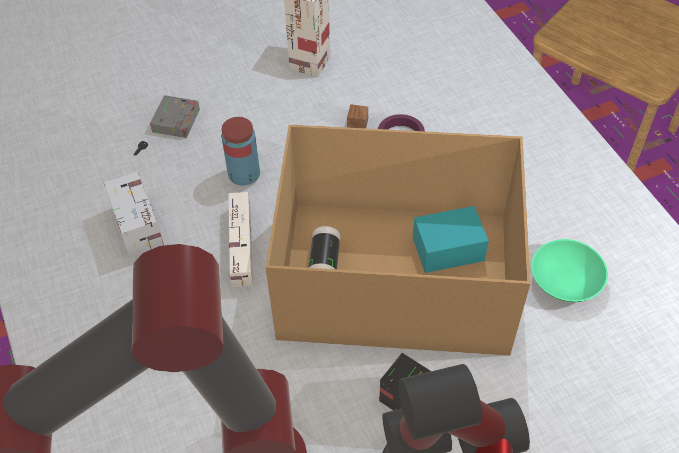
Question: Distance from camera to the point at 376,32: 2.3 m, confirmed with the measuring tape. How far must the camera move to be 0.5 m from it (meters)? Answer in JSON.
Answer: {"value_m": 1.8}

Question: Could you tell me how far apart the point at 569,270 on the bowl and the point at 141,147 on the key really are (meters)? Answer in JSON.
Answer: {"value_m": 1}

